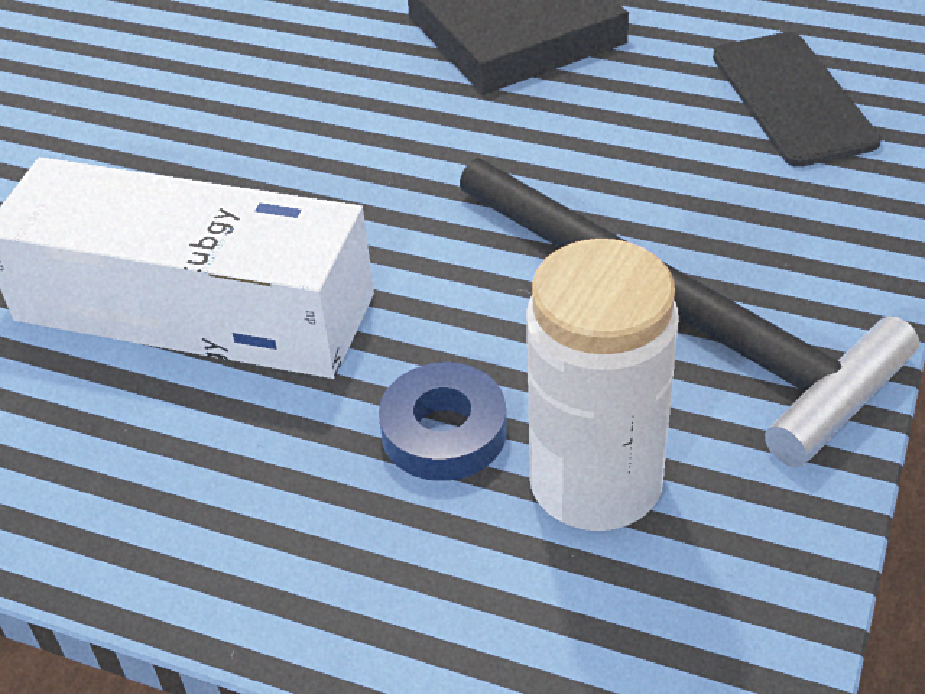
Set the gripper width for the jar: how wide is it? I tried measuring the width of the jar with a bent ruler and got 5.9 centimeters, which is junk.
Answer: Approx. 6.8 centimeters.
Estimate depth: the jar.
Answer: Approx. 62.5 centimeters.
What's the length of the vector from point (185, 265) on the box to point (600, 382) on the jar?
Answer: Approx. 26.6 centimeters.
